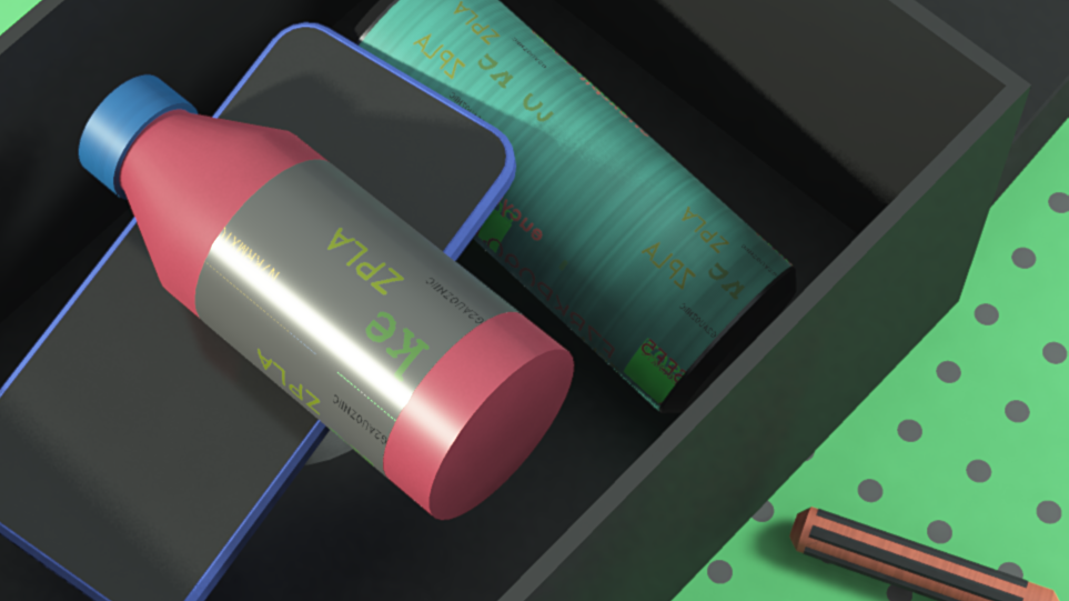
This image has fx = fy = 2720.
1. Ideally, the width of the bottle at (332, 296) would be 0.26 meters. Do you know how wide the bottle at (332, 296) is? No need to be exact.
Around 0.05 meters, I'd say.
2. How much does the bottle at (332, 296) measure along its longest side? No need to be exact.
Probably 0.14 meters.
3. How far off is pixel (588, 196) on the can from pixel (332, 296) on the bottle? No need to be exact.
The distance is about 0.1 meters.
